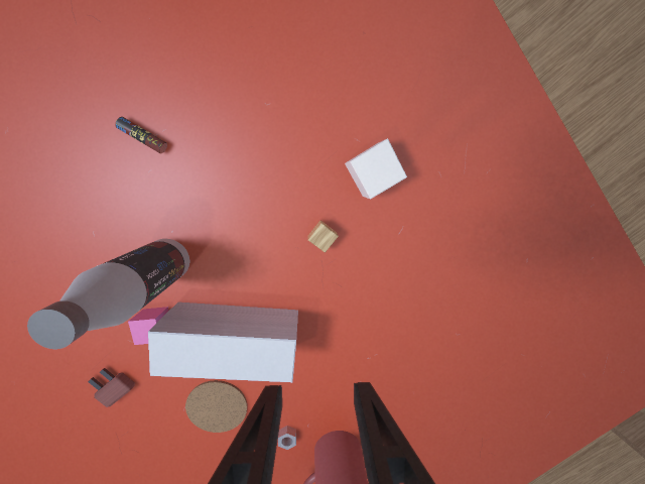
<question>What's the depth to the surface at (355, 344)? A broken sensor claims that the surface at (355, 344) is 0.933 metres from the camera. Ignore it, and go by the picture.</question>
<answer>The distance from the camera to the surface at (355, 344) is 0.39 metres.</answer>
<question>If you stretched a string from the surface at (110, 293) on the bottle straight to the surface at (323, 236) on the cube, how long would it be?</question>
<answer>The straight-line distance between the surface at (110, 293) on the bottle and the surface at (323, 236) on the cube is 0.204 metres.</answer>
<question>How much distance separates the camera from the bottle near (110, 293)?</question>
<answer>Relative to the camera, the bottle near (110, 293) sits at a depth of 0.221 metres.</answer>
